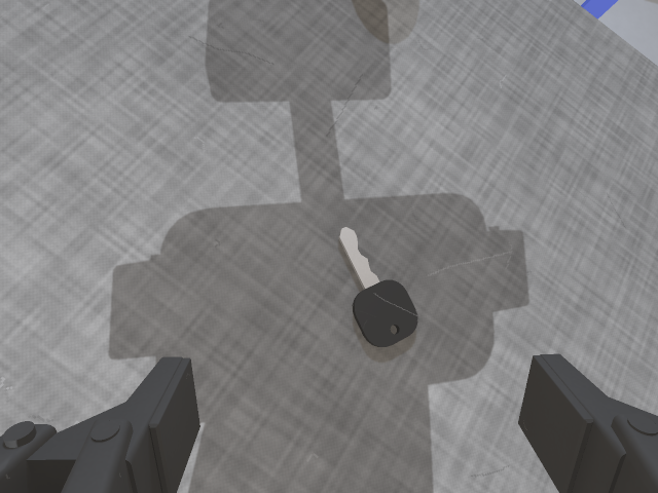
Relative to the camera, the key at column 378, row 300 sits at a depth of 16.6 cm.
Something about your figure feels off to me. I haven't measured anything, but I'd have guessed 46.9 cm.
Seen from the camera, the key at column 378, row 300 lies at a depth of 16.6 cm.
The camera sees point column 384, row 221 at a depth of 17.9 cm.
